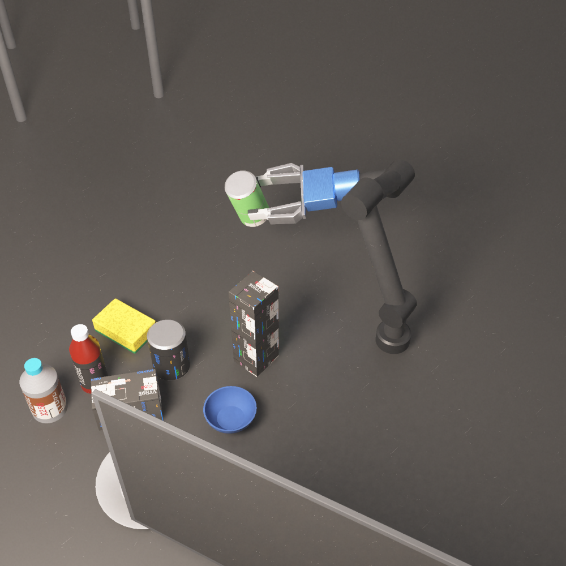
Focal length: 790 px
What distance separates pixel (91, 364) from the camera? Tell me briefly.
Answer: Looks like 150.1 cm.
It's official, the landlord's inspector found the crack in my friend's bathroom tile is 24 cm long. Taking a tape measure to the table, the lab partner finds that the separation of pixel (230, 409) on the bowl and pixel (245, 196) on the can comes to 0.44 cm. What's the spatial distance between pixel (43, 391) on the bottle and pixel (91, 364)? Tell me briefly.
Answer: roughly 10.2 cm
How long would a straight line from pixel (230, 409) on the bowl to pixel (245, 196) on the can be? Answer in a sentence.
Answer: I think there's been a mix-up: it looks like 41.9 cm, not 0.44 cm.
